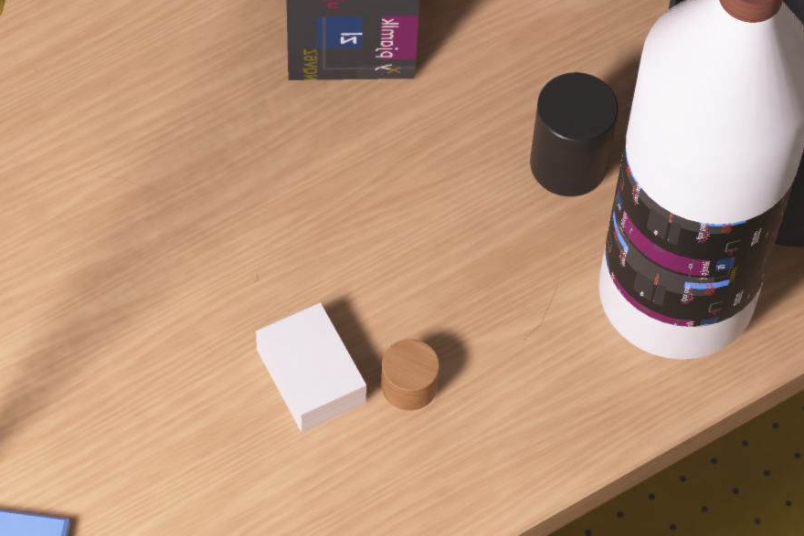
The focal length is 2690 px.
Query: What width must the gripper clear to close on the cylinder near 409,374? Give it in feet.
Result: 0.1 feet
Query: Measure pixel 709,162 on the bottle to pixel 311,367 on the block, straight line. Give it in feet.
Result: I'd say 0.9 feet.
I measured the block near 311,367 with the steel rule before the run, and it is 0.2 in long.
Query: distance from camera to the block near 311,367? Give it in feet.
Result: Around 4.8 feet.
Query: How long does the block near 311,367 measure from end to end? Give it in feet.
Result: 0.2 in can't be right. It looks like about 0.2 feet.
